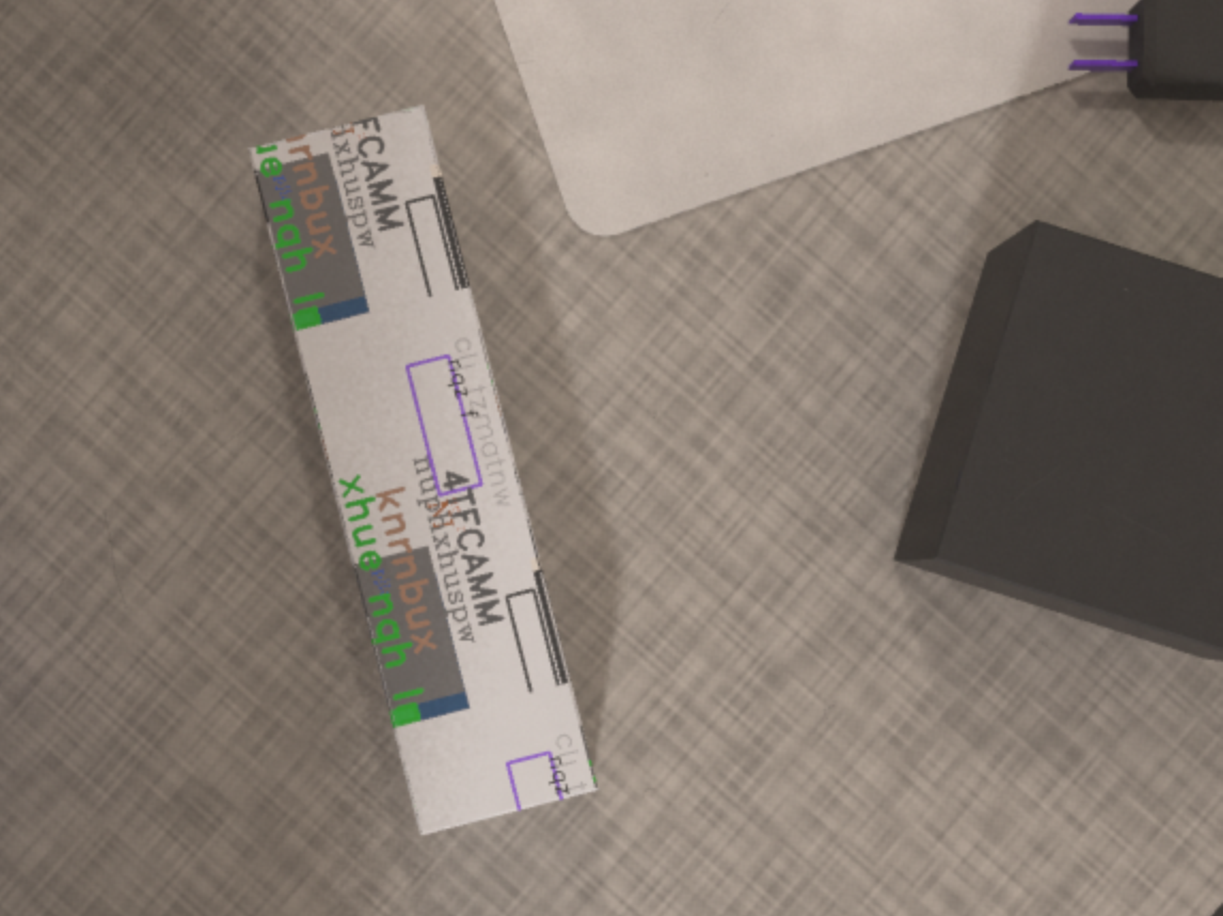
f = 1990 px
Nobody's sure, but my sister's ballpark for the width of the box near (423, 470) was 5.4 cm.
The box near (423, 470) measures 4.7 cm across.
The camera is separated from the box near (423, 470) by 51.2 cm.
